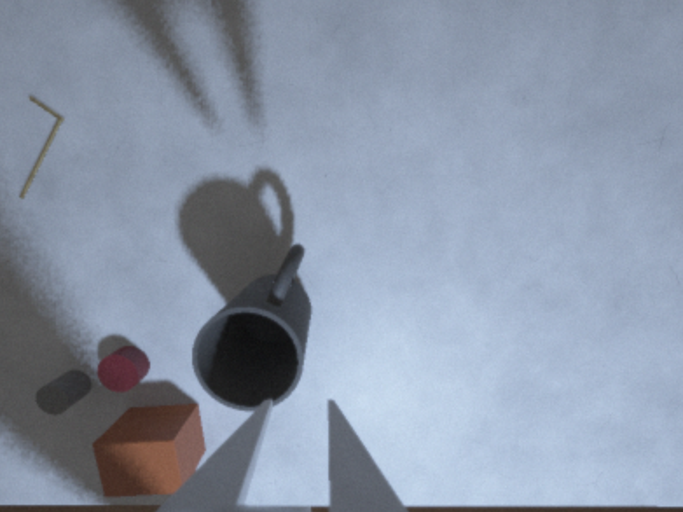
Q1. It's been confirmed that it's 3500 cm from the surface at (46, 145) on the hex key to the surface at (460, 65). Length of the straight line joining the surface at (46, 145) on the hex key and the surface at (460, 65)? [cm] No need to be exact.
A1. I think there's been a mix-up: it looks like 33 cm, not 3500 cm.

